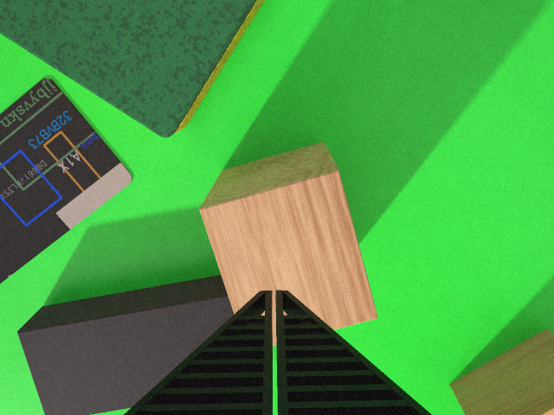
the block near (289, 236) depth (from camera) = 17 cm.
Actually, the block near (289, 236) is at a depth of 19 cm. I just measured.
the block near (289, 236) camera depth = 19 cm.
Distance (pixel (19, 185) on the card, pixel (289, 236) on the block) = 15 cm.
